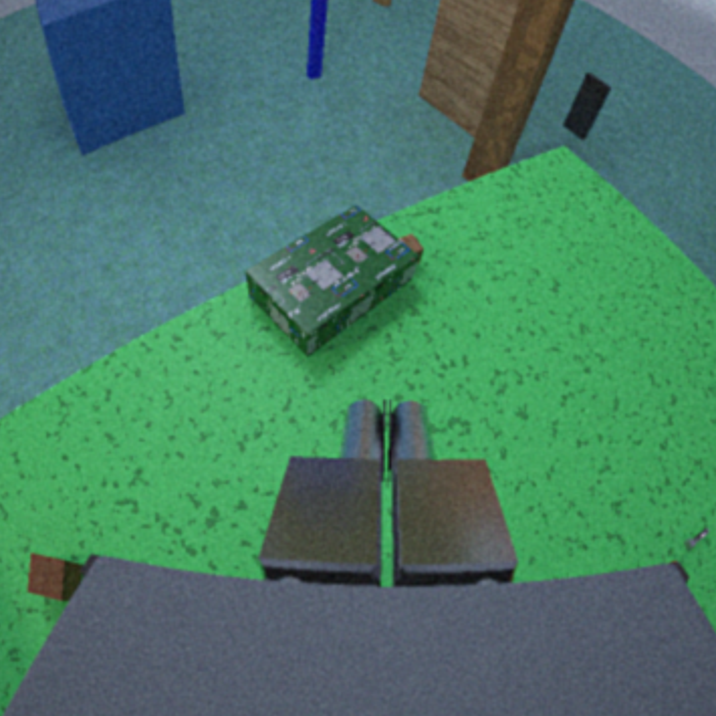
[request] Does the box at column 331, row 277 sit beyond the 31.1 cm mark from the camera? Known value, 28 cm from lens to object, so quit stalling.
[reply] No
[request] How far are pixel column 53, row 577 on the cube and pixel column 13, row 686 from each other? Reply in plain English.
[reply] Straight line: 8.1 cm.
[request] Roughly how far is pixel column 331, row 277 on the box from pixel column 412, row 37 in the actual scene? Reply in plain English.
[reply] It comes to 186 cm.
